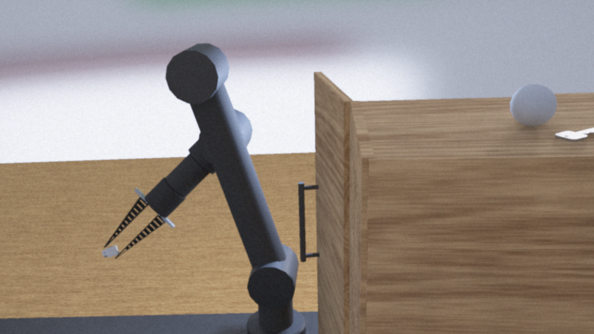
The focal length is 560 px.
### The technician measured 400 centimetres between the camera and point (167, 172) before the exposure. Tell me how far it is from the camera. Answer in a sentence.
I'll go with the given 400 centimetres.

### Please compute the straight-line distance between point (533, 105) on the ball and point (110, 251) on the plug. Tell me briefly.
Straight line: 67.6 centimetres.

